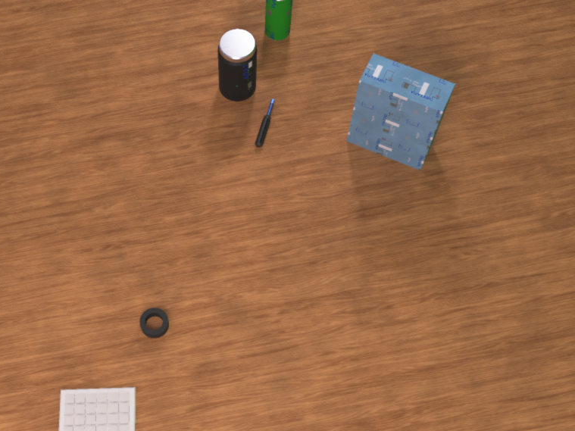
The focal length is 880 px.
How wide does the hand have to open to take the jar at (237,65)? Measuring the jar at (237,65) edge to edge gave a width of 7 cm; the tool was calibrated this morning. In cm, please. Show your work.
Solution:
Real size: about 7.0 cm (as stated)
Answer: 7.0 cm
